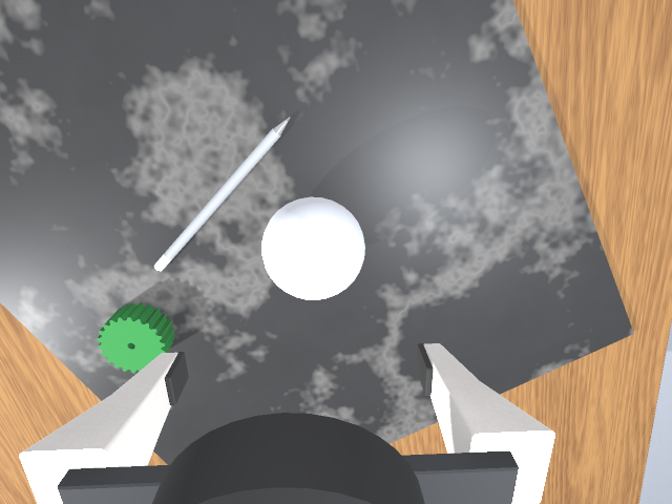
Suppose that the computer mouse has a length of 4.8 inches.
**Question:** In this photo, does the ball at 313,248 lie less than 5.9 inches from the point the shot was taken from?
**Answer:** nope

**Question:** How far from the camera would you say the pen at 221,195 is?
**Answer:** 11.1 inches

